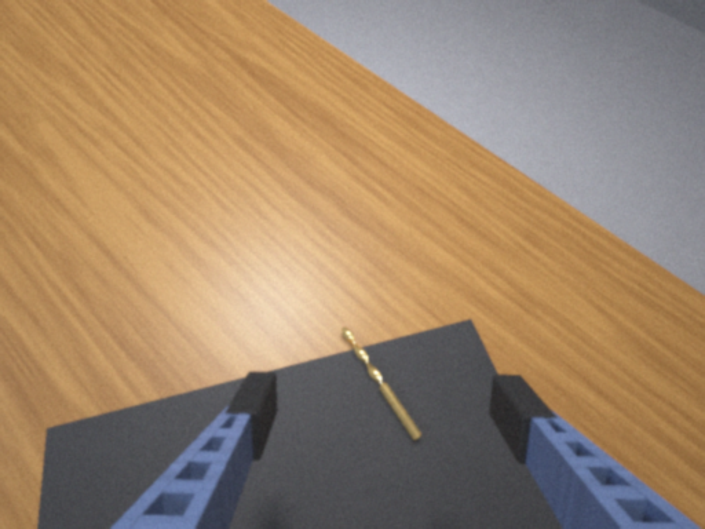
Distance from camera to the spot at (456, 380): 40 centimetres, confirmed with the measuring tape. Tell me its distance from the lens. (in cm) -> 40 centimetres
